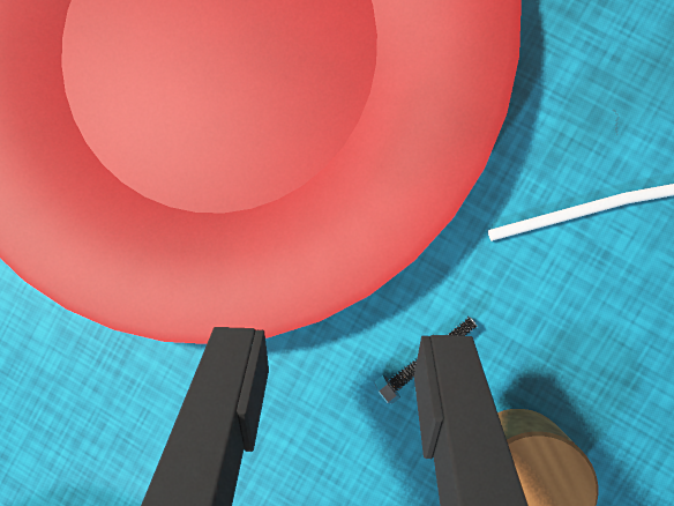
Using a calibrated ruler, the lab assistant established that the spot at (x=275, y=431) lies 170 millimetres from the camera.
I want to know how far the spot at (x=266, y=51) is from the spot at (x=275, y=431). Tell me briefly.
Measured in 3D, the distance from the spot at (x=266, y=51) to the spot at (x=275, y=431) is 139 millimetres.

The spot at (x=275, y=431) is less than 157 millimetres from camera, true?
no

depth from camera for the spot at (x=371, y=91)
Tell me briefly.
Along the camera's viewing axis, the spot at (x=371, y=91) is 162 millimetres out.

